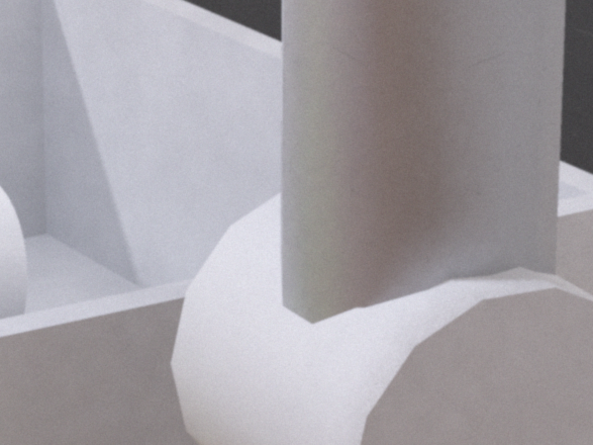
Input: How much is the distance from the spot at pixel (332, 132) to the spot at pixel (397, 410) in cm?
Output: 7 centimetres.
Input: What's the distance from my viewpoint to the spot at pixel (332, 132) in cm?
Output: 81.5 centimetres.
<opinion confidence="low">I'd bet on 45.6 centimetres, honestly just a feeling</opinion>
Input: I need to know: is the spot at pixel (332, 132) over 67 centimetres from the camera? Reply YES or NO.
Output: YES.
